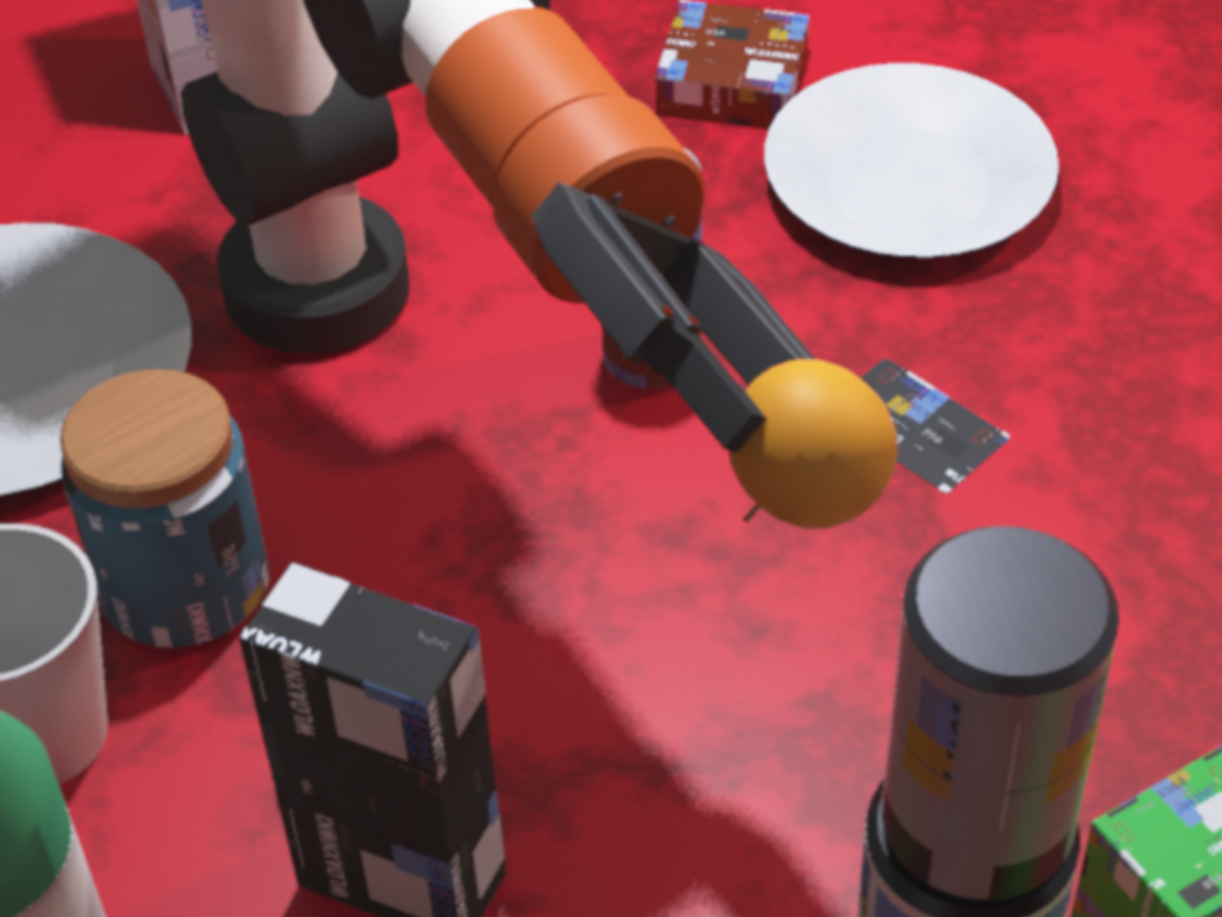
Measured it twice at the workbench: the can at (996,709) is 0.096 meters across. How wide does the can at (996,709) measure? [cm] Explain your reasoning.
Real span = 9.6 cm (as stated)
There's nothing to calculate: the width is 9.6 cm.
